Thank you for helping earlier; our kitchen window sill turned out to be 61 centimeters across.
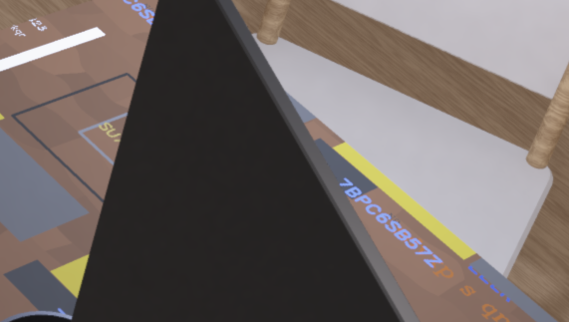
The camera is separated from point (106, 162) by 149 centimeters.
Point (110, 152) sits 151 centimeters from the camera.
